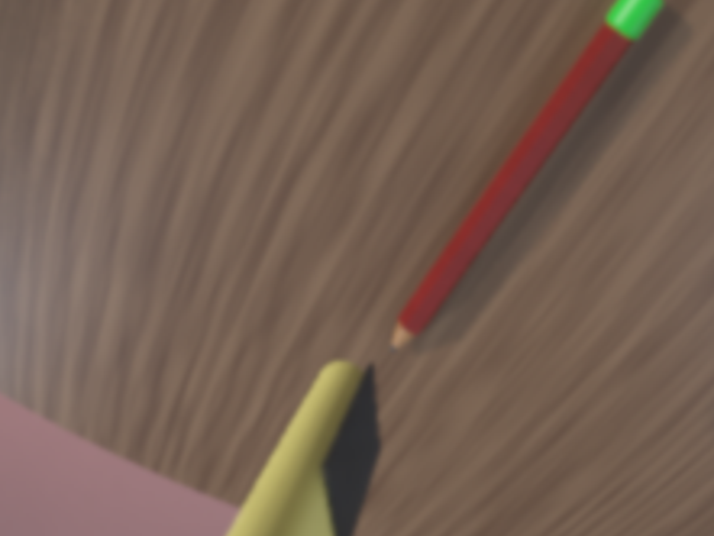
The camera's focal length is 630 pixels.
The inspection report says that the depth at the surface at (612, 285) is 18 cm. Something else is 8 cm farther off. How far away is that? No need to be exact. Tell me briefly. That comes to 26 cm.
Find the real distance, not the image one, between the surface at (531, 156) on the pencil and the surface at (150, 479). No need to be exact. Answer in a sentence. The 3D distance between the surface at (531, 156) on the pencil and the surface at (150, 479) comes to 174 cm.
